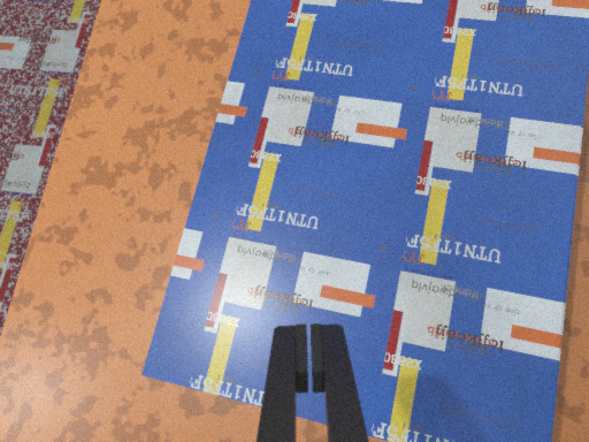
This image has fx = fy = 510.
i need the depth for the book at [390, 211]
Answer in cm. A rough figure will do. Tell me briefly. 19 centimetres, roughly.
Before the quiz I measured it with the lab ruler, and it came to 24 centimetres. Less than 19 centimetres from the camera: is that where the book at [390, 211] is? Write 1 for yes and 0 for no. 0
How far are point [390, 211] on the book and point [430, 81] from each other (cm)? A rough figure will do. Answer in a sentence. I get 7 centimetres.
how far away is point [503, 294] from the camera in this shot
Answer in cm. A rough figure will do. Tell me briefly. Depth: 22 centimetres.
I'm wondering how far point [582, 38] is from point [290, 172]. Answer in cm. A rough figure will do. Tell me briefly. Straight line: 16 centimetres.
